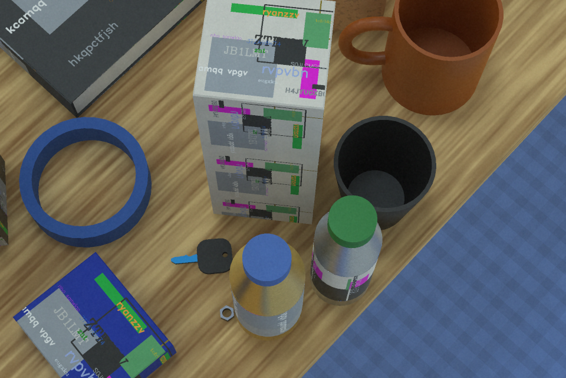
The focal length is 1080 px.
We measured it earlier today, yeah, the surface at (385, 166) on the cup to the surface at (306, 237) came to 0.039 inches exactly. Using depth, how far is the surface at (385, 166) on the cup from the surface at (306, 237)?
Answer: 0.039 inches can't be right. It looks like about 3.1 inches.
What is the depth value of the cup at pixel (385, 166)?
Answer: Roughly 31.8 inches from the viewpoint.
